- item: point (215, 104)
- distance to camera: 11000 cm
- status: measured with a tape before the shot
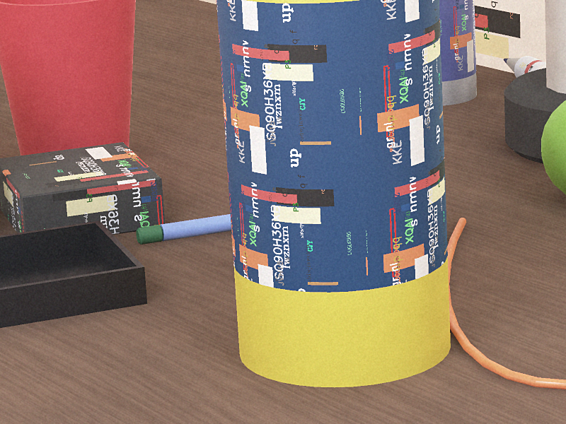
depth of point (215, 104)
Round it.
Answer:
Roughly 129 cm. The 11000 cm figure must have the wrong number or unit.
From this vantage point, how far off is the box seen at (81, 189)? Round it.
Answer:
About 102 cm.
